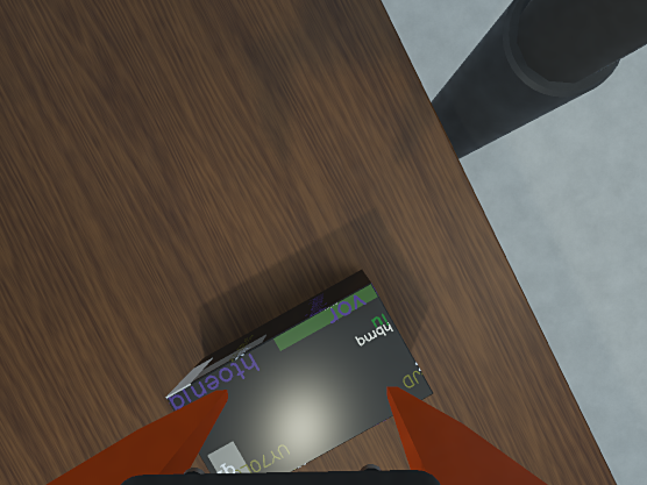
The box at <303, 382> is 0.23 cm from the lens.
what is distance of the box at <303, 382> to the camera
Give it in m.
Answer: That 0.23 cm doesn't fit this picture. I'd estimate 0.234 metres.
